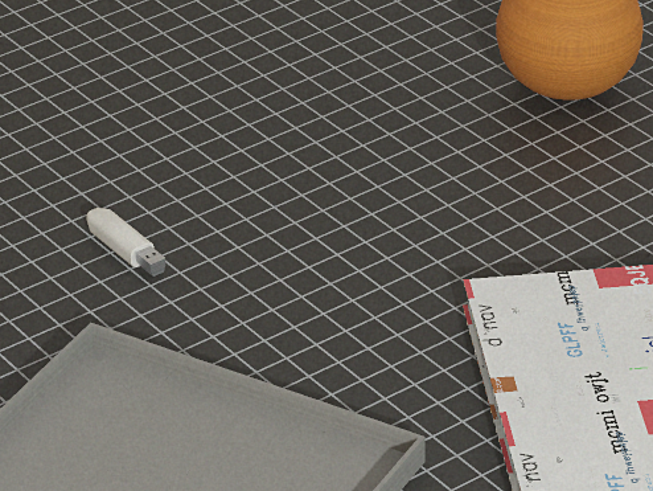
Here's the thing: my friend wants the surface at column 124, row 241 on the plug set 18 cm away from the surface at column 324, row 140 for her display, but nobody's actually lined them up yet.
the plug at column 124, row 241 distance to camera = 133 cm.
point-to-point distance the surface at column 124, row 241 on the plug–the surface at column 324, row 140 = 13 cm.
